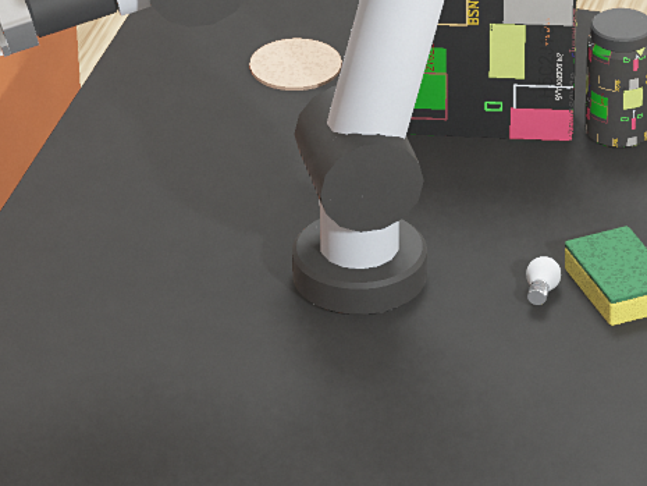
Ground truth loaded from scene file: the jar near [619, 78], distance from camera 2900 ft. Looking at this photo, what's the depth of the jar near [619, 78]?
I think there's been a mix-up: it looks like 10.6 ft, not 2900 ft.
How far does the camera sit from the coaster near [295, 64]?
11.2 ft.
